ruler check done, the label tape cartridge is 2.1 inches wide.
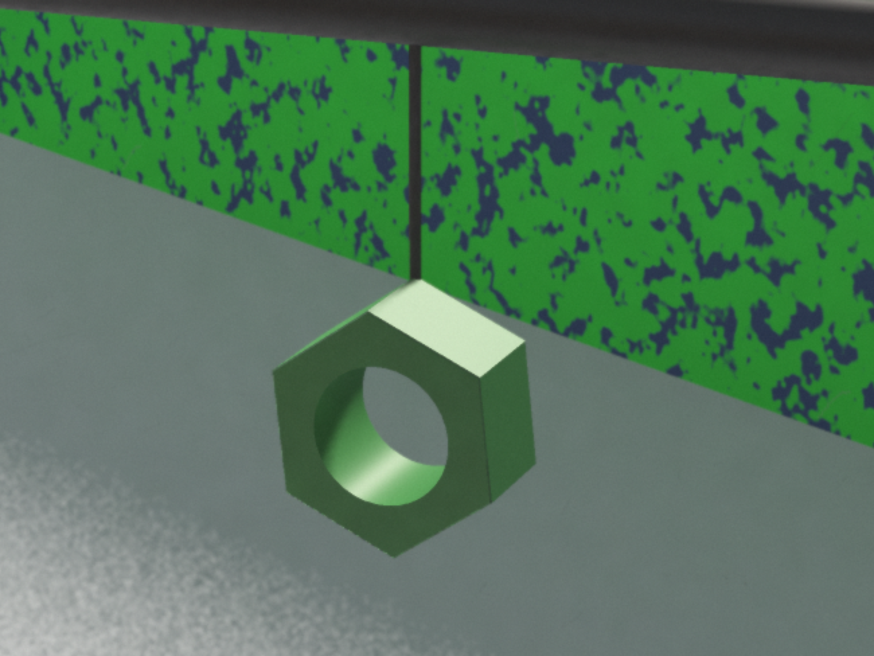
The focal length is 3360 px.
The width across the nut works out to 1.9 inches.
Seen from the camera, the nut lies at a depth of 23 inches.
